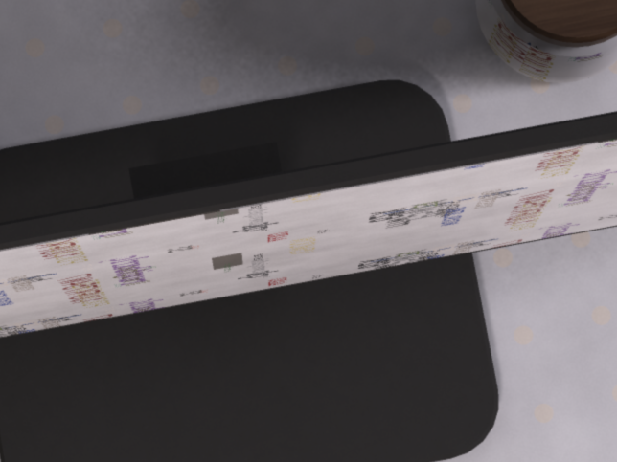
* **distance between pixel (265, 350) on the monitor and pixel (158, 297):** 0.13 meters
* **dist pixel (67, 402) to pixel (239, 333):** 0.08 meters
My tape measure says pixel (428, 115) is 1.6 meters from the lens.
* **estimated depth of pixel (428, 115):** 1.6 meters
